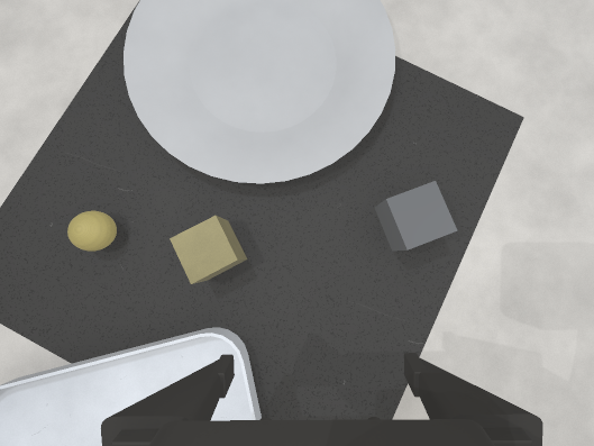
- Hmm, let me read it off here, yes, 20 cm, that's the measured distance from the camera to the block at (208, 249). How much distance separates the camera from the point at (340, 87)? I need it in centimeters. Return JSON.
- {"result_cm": 23.6}
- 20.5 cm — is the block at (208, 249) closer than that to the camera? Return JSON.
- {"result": true}
